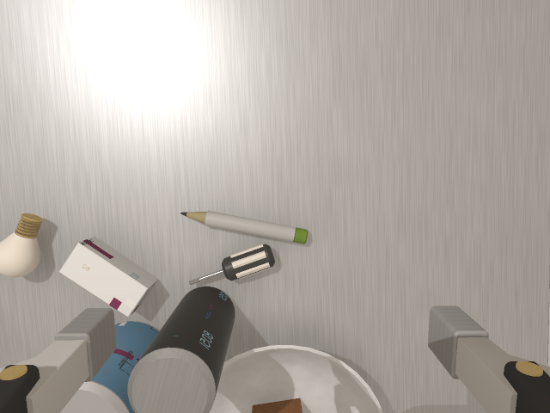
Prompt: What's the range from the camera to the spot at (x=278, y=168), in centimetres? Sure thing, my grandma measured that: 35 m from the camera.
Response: Roughly 35.1 centimeters. The 35 m figure must have the wrong number or unit.

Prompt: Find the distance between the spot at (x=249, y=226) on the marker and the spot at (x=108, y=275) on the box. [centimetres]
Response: 12.6 centimeters.

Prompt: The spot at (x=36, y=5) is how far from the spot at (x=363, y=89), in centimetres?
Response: 29.6 centimeters.

